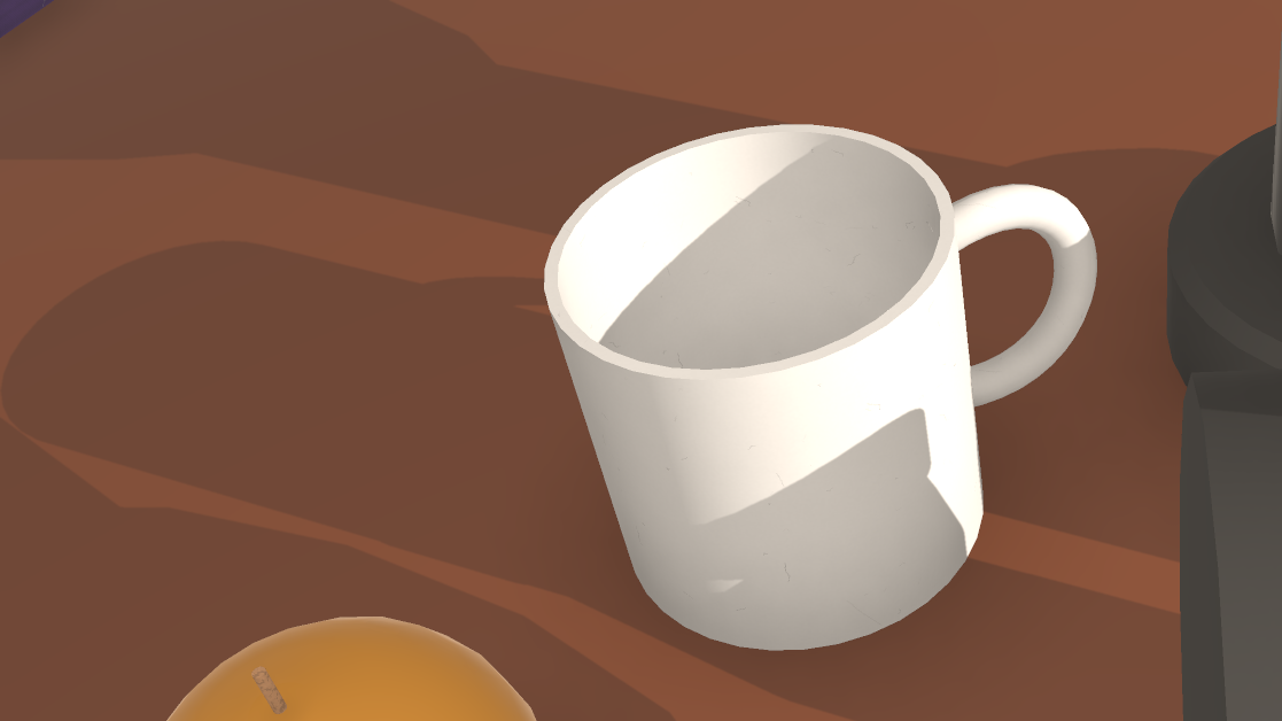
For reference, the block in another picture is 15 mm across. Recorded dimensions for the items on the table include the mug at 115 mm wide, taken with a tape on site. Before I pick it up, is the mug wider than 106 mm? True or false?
true
